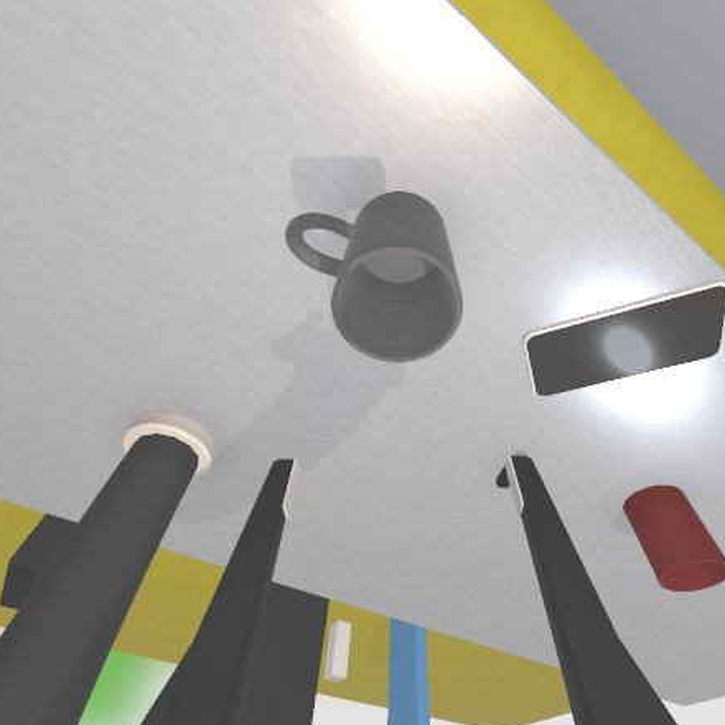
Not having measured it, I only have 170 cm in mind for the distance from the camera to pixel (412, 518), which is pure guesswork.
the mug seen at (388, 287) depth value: 30.4 cm.
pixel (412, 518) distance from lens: 51.8 cm.
